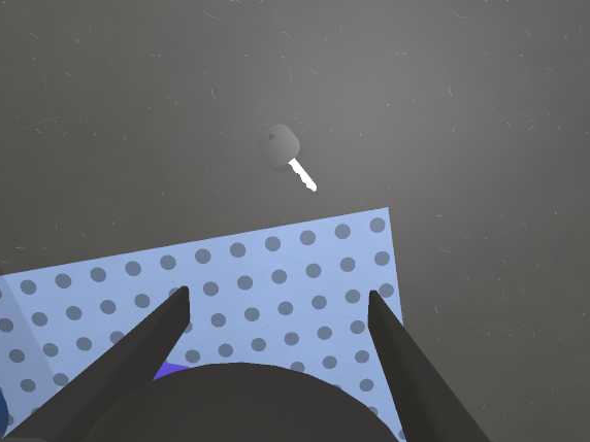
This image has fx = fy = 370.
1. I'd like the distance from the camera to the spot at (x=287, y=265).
10.8 inches
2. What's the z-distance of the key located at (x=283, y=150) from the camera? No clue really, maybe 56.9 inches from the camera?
10 inches
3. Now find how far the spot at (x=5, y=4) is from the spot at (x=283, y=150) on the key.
7.7 inches
